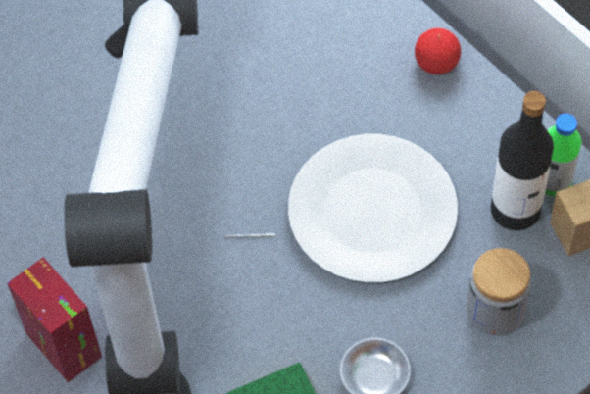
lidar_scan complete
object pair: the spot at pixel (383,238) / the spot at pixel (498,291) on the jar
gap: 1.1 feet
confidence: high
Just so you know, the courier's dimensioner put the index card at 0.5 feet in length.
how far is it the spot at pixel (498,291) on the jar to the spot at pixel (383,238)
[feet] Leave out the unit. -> 1.1
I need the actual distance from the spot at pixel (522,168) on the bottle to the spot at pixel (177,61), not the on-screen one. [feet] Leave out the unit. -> 2.8
